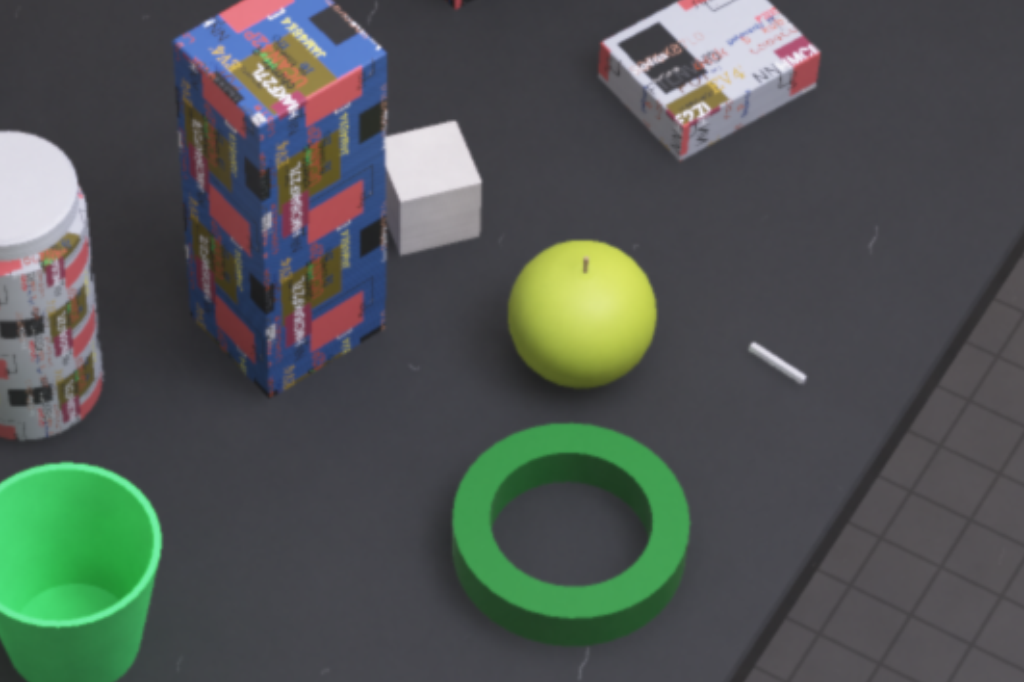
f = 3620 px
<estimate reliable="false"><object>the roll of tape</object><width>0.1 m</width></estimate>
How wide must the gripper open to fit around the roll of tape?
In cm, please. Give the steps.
Depth ≈ 167.7 cm
Endpoints: (453, 535), (688, 535)
Size in pixels = 688 - 453 = 235 px
Actual size = depth * size in pixels / focal length = 167.7 * 235 / 3620 = 10.9 cm
